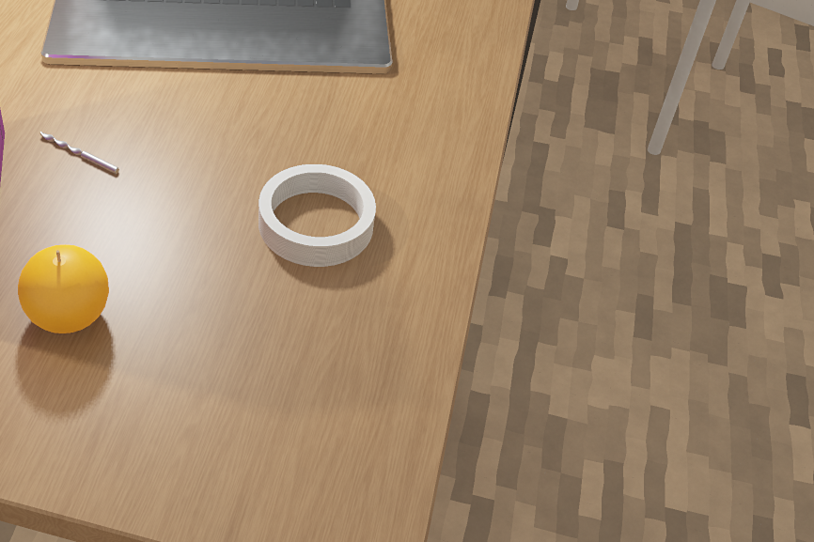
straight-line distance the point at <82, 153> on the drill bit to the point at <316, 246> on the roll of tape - 24 centimetres
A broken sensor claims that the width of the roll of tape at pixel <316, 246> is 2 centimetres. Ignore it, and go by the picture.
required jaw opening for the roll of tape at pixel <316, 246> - 9 centimetres
